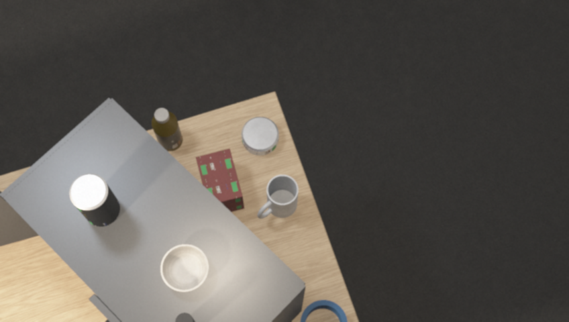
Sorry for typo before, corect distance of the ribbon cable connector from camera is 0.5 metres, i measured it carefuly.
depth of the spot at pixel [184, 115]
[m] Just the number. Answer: 2.8
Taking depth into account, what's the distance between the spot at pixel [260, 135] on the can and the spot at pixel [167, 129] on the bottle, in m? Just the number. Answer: 0.2
